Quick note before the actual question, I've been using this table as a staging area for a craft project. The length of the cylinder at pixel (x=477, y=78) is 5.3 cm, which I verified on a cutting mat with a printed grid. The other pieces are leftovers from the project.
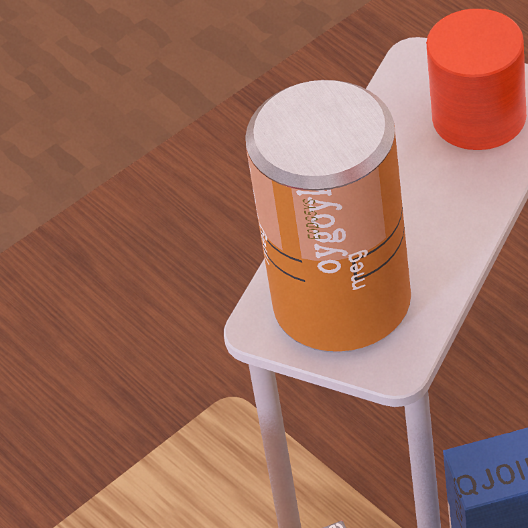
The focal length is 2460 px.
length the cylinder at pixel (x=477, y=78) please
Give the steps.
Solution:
Real size = 5.3 cm (from the question)
Answer: 5.3 cm
